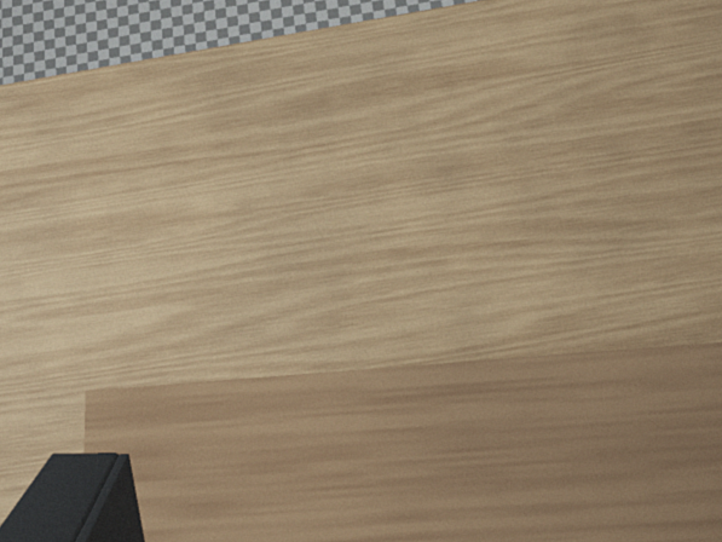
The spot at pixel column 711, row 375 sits 0.239 meters from the camera.
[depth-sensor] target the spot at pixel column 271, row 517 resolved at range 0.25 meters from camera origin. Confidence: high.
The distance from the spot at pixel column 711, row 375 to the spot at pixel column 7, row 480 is 0.244 meters.
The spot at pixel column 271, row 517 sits 0.25 meters from the camera.
